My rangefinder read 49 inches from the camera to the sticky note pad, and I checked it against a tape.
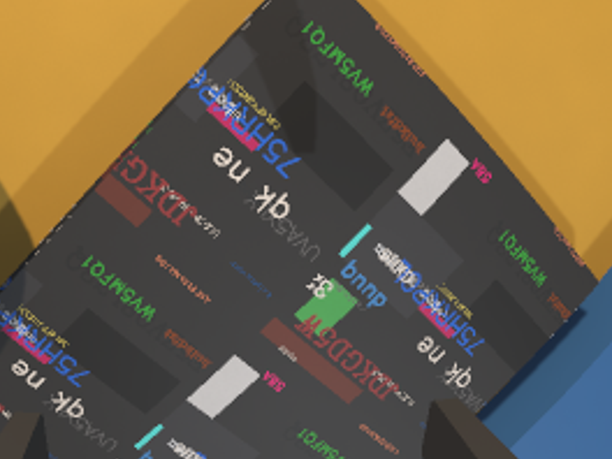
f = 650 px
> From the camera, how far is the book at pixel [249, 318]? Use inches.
7 inches.
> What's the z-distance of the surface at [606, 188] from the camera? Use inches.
8 inches.
